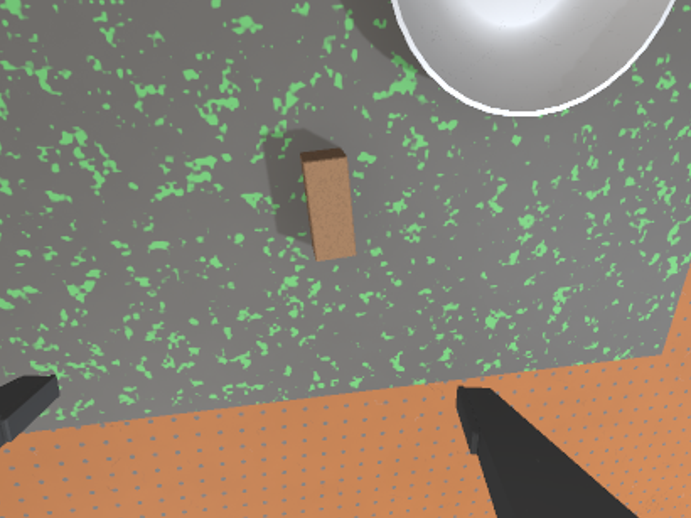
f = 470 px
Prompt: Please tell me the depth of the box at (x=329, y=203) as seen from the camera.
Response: 0.29 m

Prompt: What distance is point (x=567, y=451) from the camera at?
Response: 0.468 m

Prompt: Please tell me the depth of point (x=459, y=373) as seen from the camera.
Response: 0.402 m

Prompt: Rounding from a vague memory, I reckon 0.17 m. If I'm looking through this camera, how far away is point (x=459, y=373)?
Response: 0.402 m

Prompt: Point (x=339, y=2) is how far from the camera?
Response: 0.269 m

